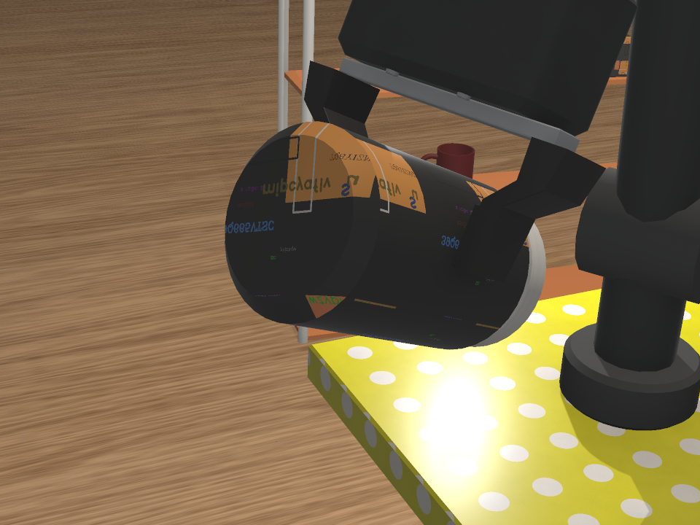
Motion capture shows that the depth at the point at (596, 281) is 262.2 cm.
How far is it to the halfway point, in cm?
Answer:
It works out to 131.1 cm.
